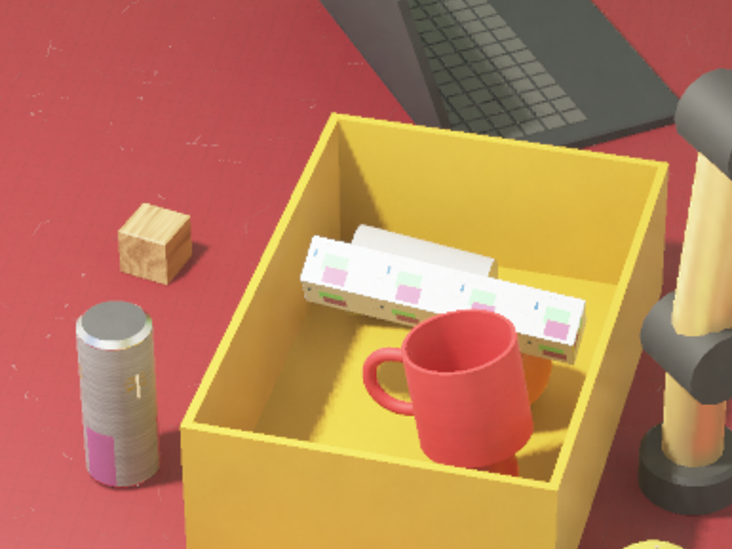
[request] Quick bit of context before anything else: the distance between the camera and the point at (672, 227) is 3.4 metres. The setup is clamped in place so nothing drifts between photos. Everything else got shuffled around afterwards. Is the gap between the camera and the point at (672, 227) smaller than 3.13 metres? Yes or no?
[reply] No.
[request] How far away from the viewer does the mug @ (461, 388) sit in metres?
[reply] Roughly 2.94 metres.
